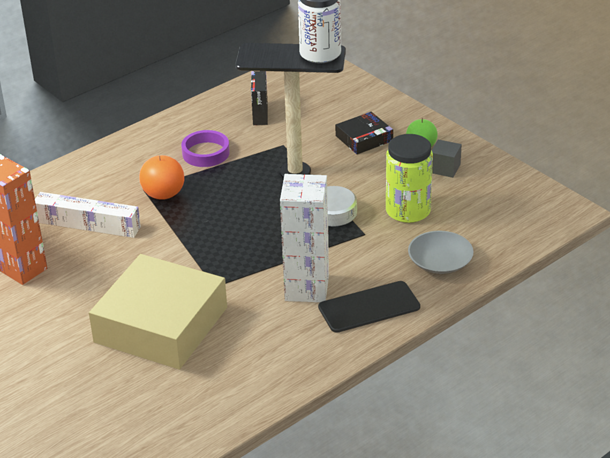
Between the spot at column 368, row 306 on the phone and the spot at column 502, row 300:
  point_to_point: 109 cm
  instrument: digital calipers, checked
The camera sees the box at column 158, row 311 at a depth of 222 cm.
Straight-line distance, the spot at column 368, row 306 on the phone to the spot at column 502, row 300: 109 cm.
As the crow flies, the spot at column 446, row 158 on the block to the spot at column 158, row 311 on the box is 67 cm.
